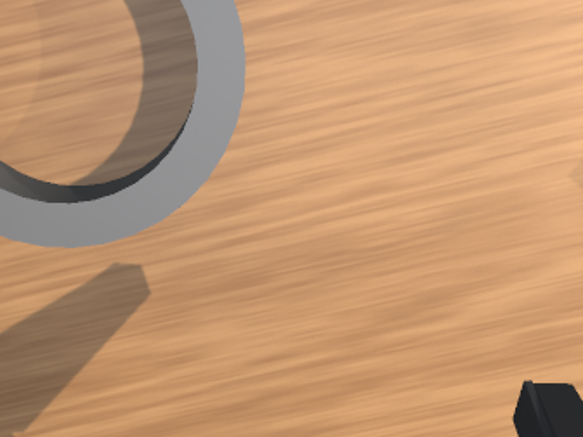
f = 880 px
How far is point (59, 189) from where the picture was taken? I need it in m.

About 0.259m.

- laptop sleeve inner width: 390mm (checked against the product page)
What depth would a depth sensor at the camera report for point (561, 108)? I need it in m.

About 0.273m.

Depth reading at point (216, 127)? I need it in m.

About 0.242m.

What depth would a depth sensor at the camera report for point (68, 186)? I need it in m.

About 0.265m.

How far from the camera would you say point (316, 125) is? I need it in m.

About 0.268m.

